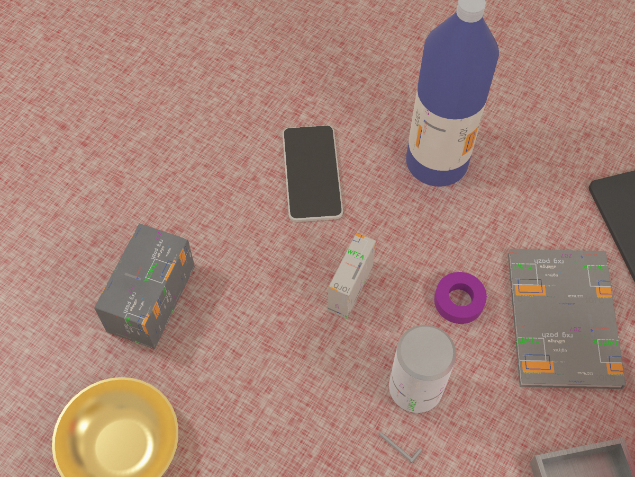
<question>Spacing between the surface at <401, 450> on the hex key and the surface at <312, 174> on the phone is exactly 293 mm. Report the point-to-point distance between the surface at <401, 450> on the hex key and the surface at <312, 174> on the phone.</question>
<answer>I get 293 mm.</answer>
